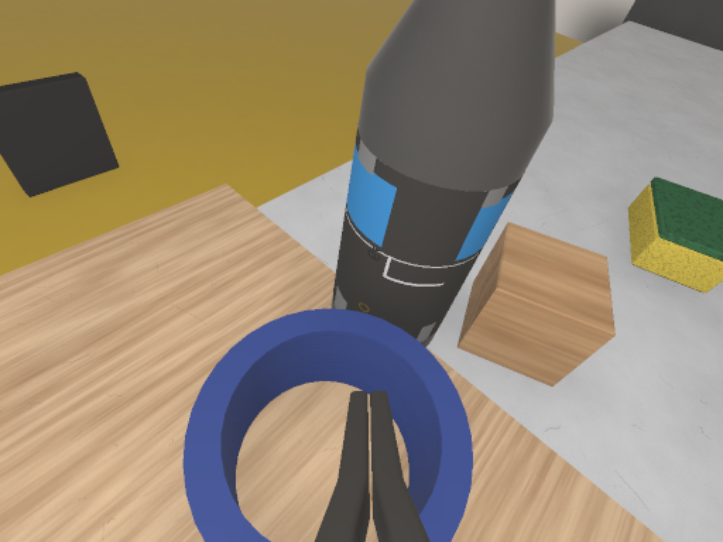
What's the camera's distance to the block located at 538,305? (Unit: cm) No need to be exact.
17 centimeters
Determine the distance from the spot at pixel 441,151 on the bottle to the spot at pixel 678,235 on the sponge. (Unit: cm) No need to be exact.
25 centimeters
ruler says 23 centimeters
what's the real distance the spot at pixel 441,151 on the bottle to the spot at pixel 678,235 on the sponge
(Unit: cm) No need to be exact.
23 centimeters
